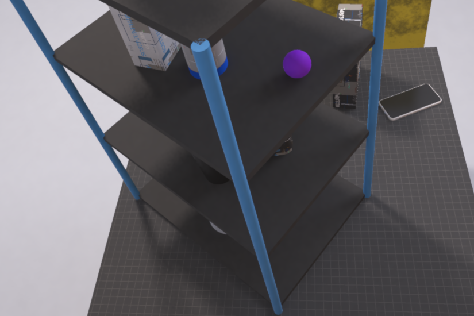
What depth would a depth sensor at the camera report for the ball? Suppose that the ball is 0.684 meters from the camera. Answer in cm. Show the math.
Distance ≈ 68.4 cm (your figure)
So the depth is 68.4 cm.
